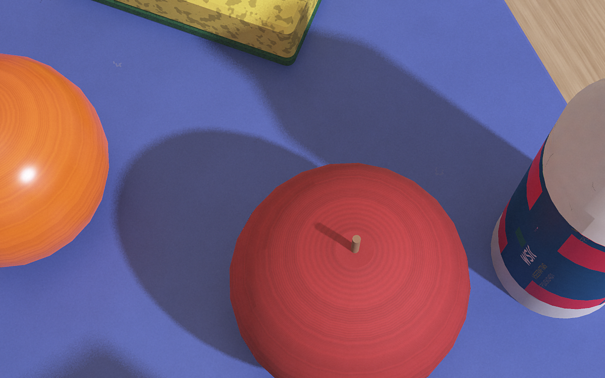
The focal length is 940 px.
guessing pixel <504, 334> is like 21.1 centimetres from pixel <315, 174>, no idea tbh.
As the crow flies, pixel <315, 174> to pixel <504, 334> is 10.3 centimetres.
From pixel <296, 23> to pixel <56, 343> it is 15.4 centimetres.
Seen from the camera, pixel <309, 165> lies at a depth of 37.7 centimetres.
